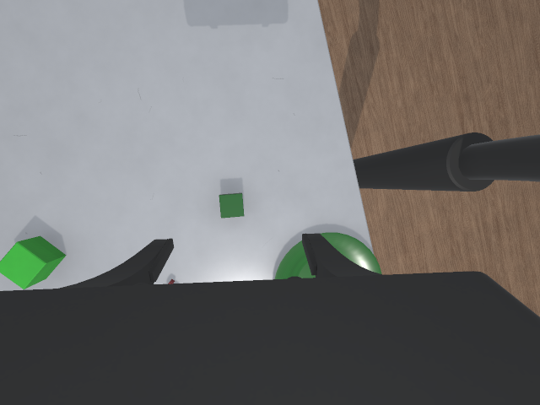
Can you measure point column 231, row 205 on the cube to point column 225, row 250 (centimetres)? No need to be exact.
8 centimetres.
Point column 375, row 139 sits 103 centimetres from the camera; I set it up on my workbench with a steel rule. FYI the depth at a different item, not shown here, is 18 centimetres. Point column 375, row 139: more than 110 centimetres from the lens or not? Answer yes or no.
No.
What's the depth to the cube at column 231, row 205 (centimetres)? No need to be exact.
35 centimetres.
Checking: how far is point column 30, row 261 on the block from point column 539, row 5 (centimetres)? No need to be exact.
168 centimetres.
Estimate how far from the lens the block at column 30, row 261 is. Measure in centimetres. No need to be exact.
33 centimetres.
